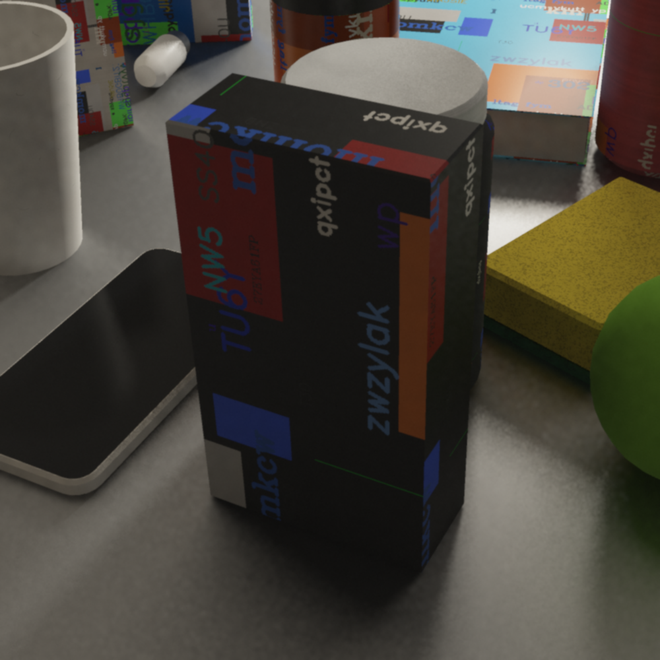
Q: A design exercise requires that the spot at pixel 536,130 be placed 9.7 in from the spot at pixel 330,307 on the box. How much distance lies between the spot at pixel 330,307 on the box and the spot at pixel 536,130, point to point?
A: 12.4 in.
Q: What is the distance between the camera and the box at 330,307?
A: 14.5 in.
